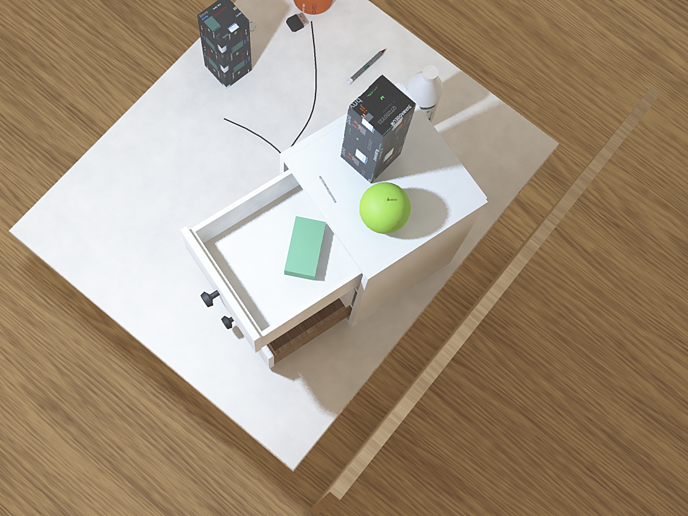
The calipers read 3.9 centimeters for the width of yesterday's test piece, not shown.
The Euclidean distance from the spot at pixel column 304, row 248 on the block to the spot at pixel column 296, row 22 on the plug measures 65 centimeters.
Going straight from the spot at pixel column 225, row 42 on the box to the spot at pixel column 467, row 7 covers 124 centimeters.
